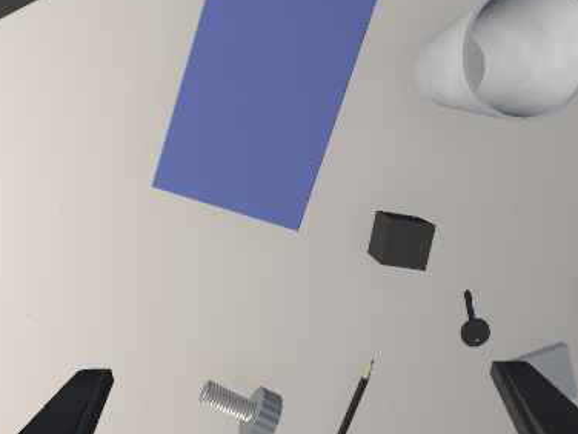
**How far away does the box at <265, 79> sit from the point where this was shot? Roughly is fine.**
36 cm

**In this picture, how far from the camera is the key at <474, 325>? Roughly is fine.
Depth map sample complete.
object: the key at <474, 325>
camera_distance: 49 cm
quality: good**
49 cm

